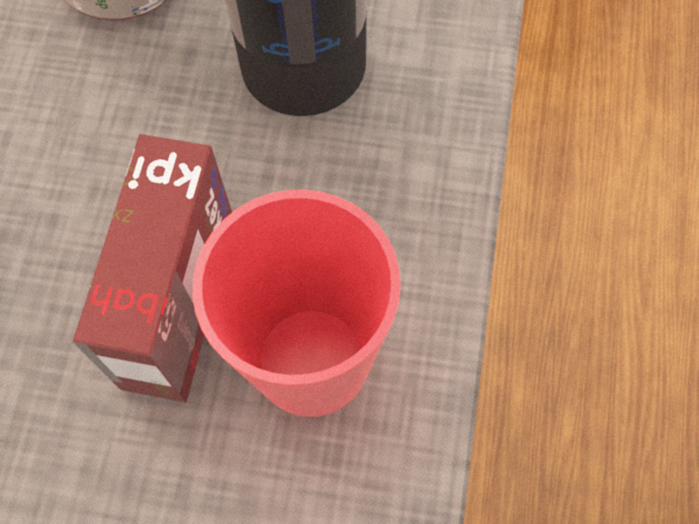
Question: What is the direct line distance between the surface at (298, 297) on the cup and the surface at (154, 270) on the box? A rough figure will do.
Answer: 7 cm

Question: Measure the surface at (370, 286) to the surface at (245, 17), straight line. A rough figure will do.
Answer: 12 cm

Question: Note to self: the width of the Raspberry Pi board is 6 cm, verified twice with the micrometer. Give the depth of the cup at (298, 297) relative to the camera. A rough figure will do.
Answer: 37 cm

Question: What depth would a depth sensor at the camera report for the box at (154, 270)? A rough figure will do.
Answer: 32 cm

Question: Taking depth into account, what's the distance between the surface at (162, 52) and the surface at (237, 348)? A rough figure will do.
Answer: 18 cm

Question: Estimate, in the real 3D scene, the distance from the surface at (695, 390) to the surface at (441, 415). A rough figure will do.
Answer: 100 cm

